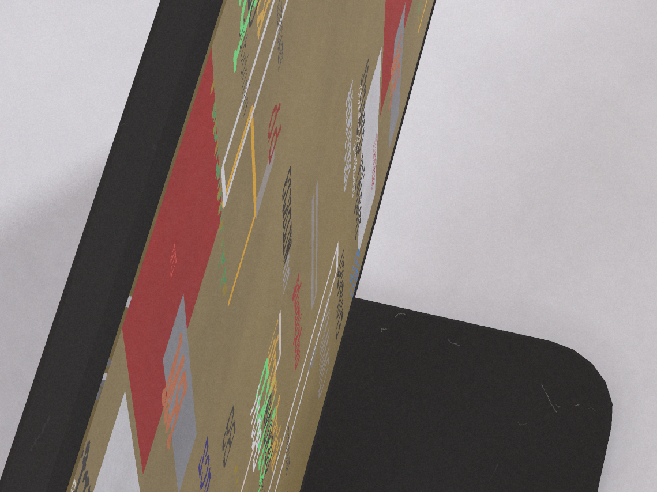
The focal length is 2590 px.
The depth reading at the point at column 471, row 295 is 88 cm.
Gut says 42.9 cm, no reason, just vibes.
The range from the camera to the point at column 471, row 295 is 88 cm.
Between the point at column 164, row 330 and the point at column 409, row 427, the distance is 42.5 cm.
